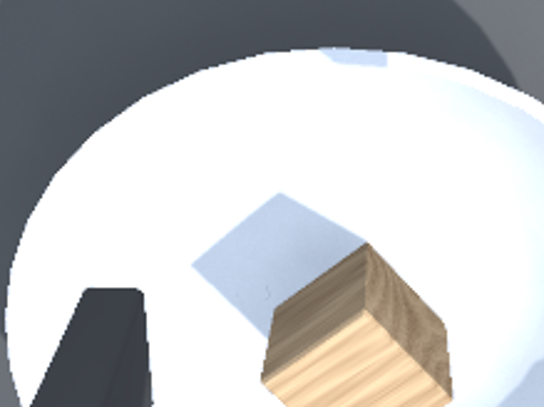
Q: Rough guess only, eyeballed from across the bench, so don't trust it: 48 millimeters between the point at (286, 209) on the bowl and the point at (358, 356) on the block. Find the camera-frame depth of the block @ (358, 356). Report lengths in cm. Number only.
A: 21.6
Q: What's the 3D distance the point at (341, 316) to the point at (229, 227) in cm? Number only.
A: 4.4
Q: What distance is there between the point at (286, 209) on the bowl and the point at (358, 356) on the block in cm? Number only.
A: 4.5
